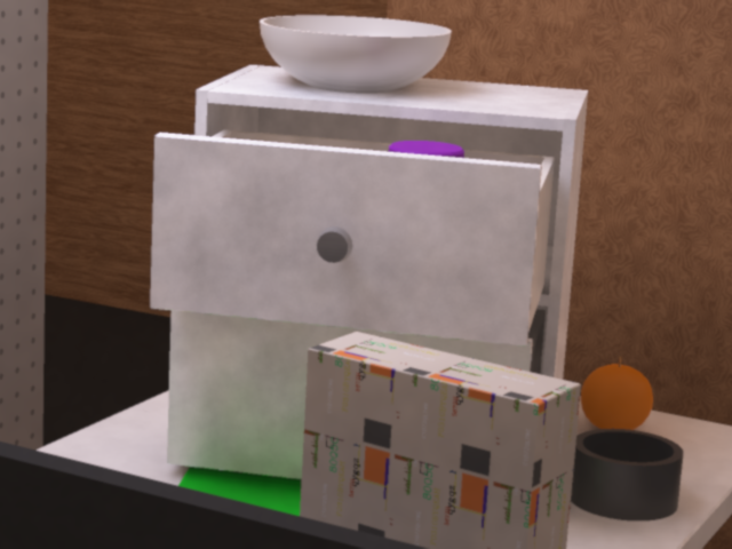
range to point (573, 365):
2 m
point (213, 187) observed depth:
1.3 m
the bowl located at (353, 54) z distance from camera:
1.5 m
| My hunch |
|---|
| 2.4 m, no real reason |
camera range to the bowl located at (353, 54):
1.5 m
